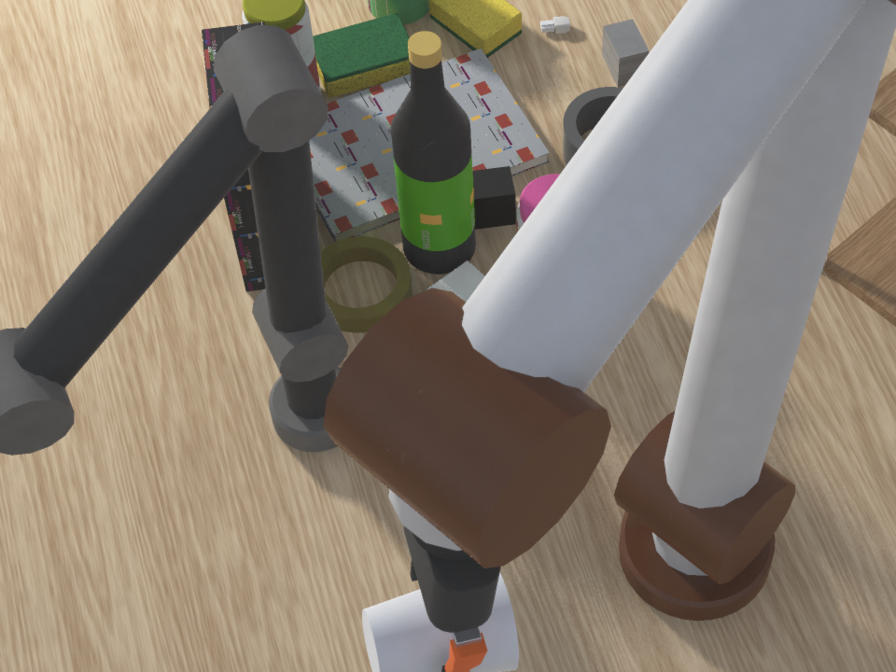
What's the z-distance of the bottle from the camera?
165 cm

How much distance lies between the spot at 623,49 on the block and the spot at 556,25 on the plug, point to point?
10 cm

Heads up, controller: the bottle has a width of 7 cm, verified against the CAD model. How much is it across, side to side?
7 cm

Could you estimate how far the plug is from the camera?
186 cm

